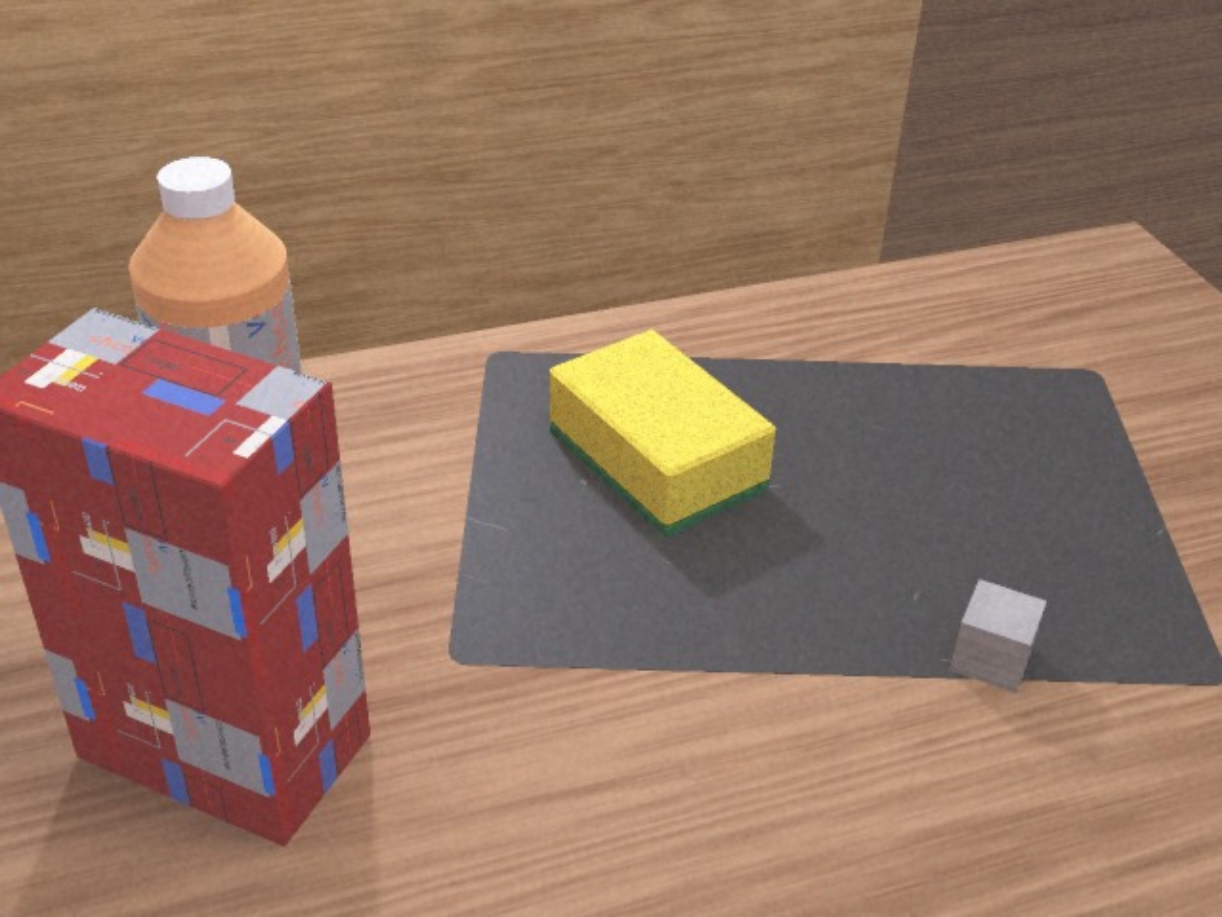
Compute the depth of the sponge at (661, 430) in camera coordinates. 65.6 cm.
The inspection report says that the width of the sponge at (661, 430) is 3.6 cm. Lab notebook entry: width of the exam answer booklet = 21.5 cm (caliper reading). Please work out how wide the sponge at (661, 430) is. 3.6 cm.
